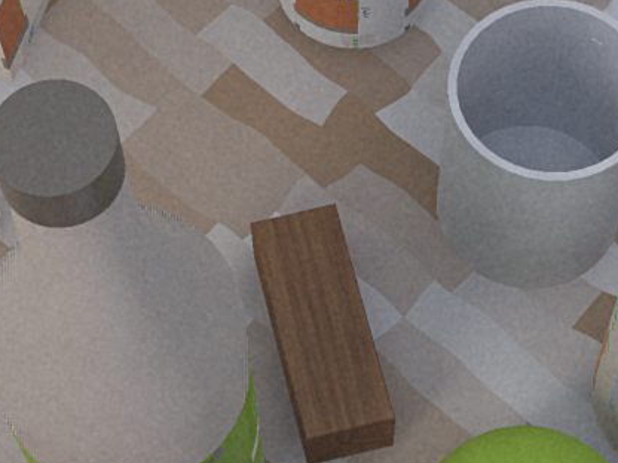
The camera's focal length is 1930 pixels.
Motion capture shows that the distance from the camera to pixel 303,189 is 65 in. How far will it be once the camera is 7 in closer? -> That comes to 58 in.
